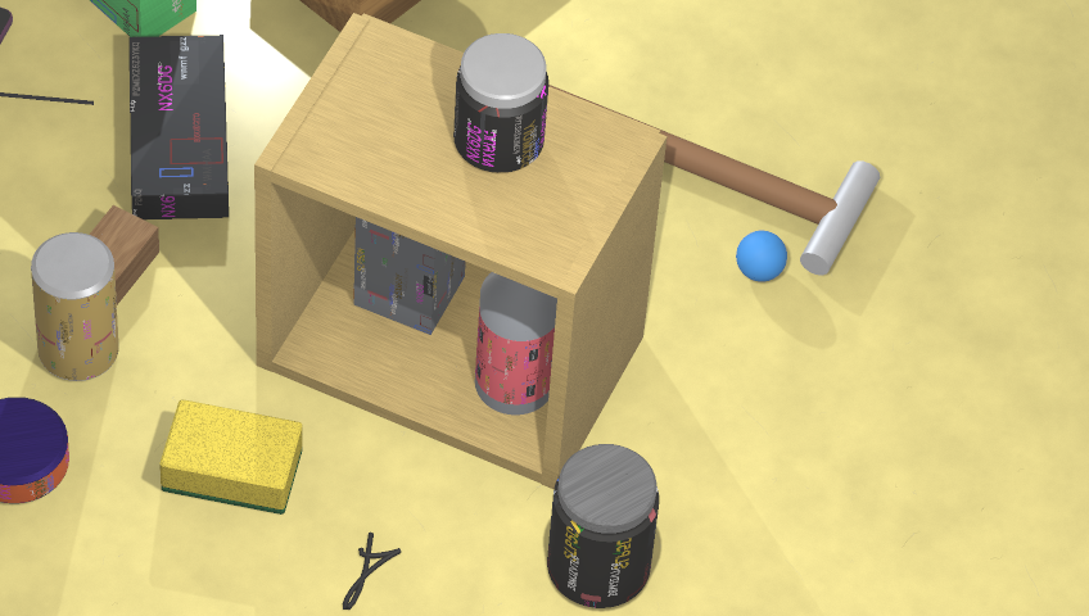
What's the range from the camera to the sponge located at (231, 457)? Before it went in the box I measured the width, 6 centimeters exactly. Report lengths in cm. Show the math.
Physical size ≈ 6.0 cm (as stated)
Edges: (222, 502), (240, 411)
Apparent size = √((240 − 222)² + (502 − 411)²) = 93 px
Focal length ≈ 4230 px
Depth = focal length × physical size ÷ apparent size = 4230 × 6.0 ÷ 93 = 272.9 cm
